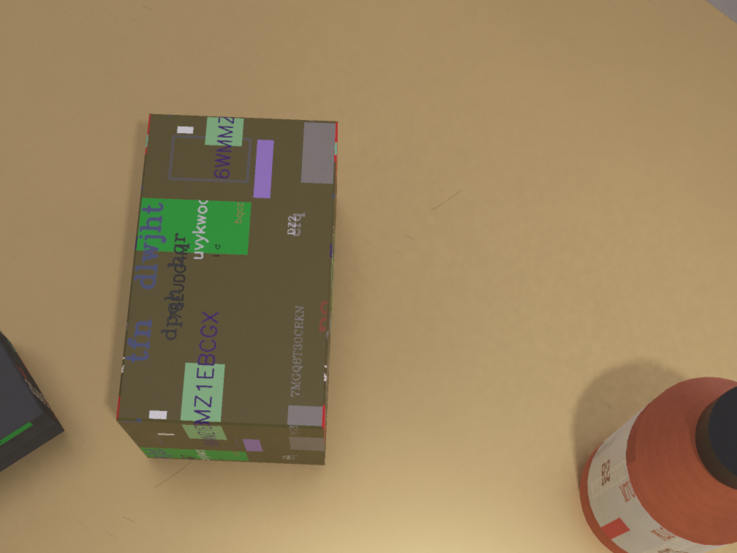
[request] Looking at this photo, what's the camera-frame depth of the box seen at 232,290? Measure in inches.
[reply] I'd estimate 15.8 in.
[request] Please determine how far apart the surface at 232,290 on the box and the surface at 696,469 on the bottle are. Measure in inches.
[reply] They're about 6.5 in apart.
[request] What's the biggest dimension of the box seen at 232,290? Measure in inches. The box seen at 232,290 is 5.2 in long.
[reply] It's 5.2 in, as stated.
